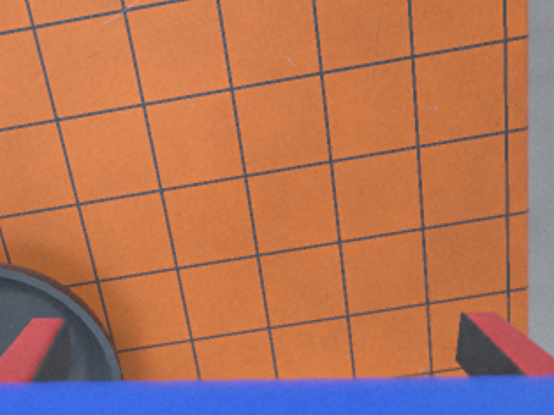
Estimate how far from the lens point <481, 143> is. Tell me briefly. The distance between the lens and point <481, 143> is 9.3 inches.
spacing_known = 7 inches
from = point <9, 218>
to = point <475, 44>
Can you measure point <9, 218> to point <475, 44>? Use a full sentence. The direct distance between point <9, 218> and point <475, 44> works out to 7 inches.
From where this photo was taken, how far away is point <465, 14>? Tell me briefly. The scene depth at point <465, 14> is 8.8 inches.
